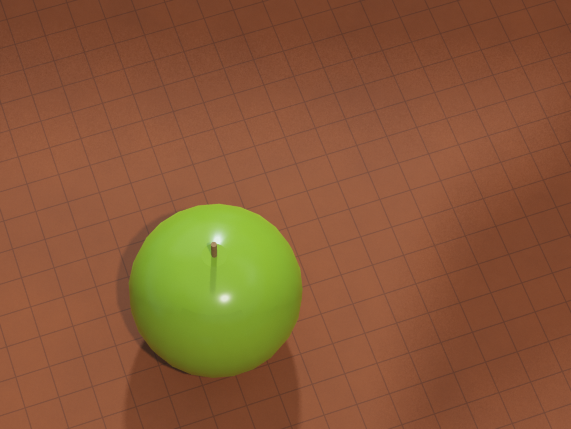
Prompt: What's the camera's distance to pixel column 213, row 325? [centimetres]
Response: 72.4 centimetres.

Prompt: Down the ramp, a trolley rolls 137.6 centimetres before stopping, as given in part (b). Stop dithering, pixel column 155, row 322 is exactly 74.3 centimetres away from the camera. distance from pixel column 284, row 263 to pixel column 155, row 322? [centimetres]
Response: 6.2 centimetres.

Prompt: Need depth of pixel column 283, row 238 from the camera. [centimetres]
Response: 76.5 centimetres.

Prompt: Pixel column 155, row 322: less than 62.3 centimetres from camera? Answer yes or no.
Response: No.

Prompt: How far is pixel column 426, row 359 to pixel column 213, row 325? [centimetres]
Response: 11.5 centimetres.

